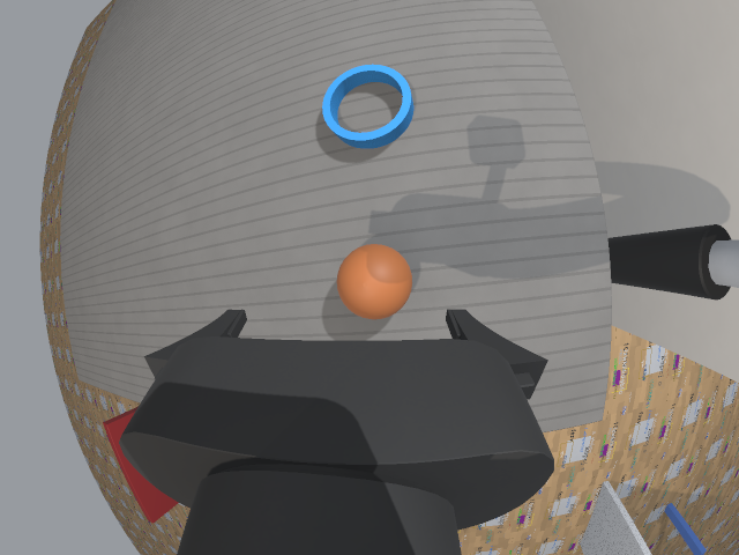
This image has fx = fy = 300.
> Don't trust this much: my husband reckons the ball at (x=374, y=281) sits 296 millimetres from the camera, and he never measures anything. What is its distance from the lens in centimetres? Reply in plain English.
The depth of the ball at (x=374, y=281) is 23.5 centimeters.
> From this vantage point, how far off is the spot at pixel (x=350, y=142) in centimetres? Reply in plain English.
The distance from the camera to the spot at pixel (x=350, y=142) is 28.8 centimeters.
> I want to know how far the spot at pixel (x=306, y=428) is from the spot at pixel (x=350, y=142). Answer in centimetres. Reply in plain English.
The 3D distance between the spot at pixel (x=306, y=428) and the spot at pixel (x=350, y=142) comes to 29.1 centimeters.
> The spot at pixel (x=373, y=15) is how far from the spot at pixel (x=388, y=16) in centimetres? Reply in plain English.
A string stretched from the spot at pixel (x=388, y=16) to the spot at pixel (x=373, y=15) would measure 2 centimeters.
